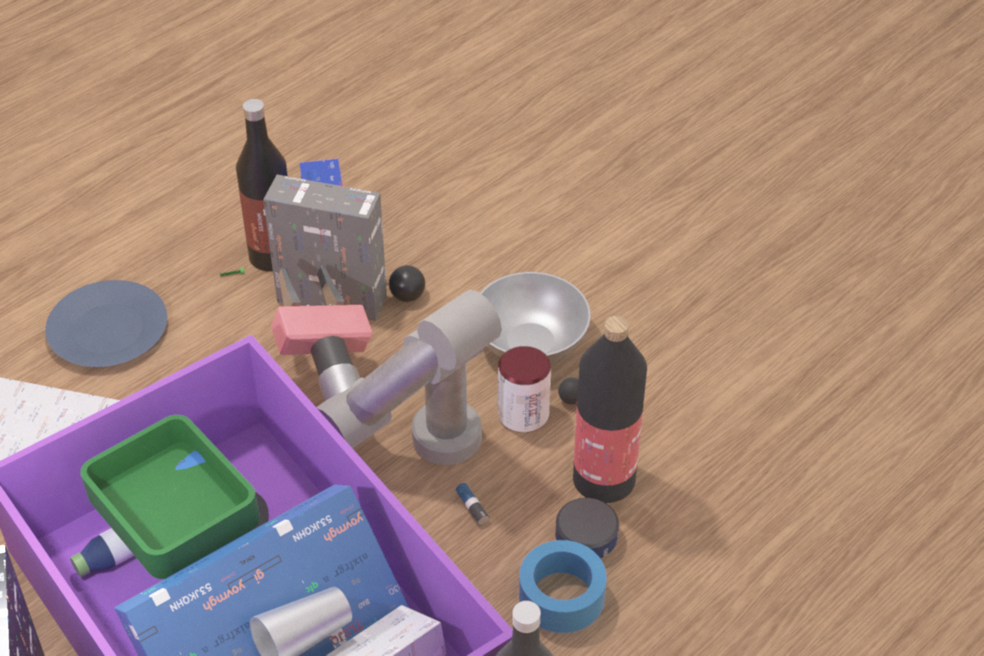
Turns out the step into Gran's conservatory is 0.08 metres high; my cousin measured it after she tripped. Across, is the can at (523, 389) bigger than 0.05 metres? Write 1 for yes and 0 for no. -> 1
